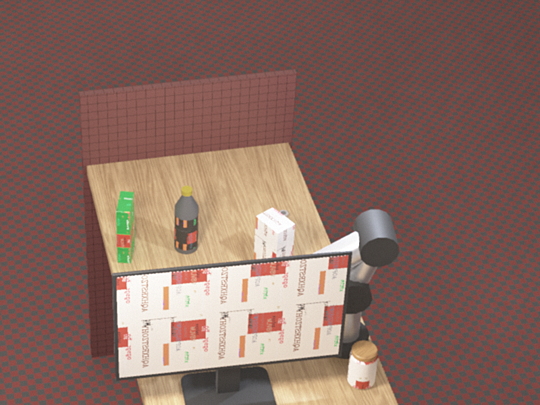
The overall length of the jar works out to 0.12 m.
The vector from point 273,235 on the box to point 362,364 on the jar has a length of 0.47 m.
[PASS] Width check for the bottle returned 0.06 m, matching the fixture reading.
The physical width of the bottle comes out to 0.06 m.
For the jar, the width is 0.06 m.
